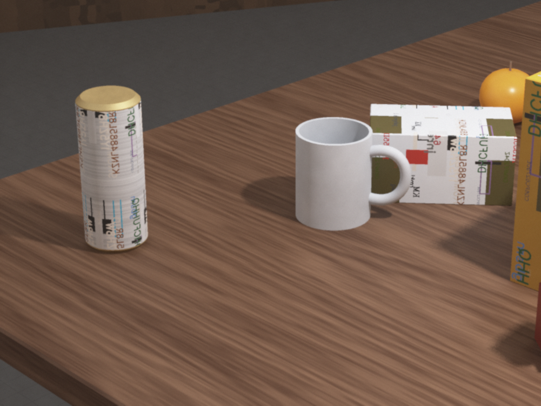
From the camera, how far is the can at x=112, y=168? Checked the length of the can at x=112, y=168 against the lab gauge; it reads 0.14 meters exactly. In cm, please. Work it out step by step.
Actual size ≈ 14.0 cm (your figure)
Edges: (107, 86), (115, 252)
Apparent size = √((115 − 107)² + (252 − 86)²) = 166 px
Focal length ≈ 1300 px
Depth = focal length × actual size ÷ apparent size = 1300 × 14.0 ÷ 166 = 109.6 cm
